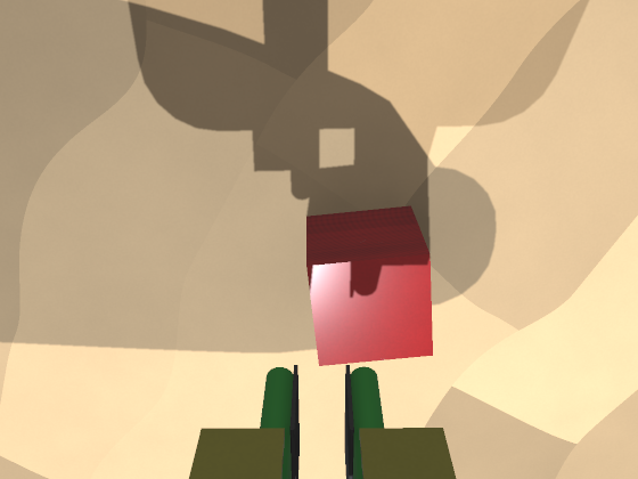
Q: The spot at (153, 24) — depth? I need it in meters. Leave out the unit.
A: 0.18
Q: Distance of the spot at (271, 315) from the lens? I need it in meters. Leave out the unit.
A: 0.225
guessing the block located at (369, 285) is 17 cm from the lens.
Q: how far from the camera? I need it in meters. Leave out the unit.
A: 0.179
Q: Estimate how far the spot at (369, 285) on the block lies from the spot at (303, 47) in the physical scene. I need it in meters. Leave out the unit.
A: 0.073
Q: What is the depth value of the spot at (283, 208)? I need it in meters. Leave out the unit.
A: 0.206
